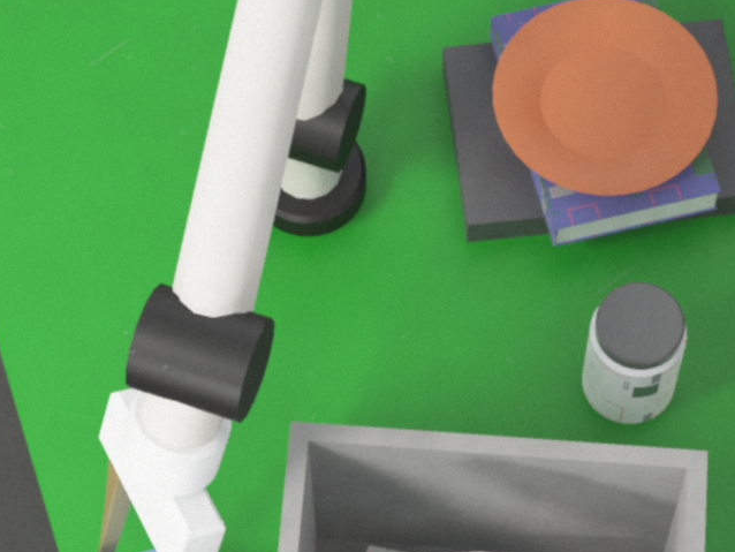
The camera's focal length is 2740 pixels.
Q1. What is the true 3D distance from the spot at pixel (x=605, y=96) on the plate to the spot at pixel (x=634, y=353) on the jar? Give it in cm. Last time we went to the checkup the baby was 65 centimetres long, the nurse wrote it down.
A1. 26 centimetres

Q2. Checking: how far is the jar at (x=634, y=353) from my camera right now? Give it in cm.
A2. 209 centimetres

